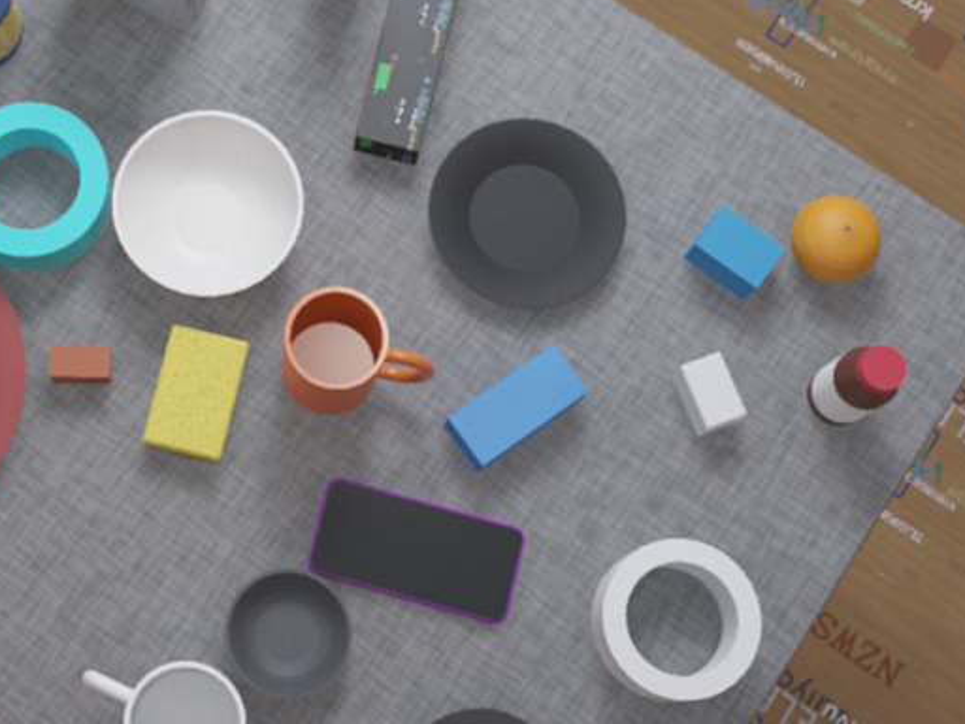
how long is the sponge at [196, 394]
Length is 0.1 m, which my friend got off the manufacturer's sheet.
0.1 m
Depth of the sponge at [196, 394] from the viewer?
approx. 1.68 m
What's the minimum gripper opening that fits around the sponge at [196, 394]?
approx. 0.06 m
